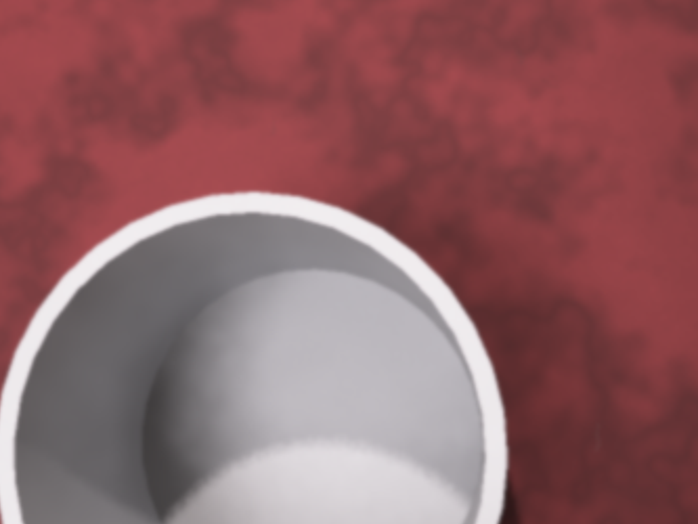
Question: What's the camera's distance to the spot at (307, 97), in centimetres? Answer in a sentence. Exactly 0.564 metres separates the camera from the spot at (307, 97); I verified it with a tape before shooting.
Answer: It's 56.4 cm away.

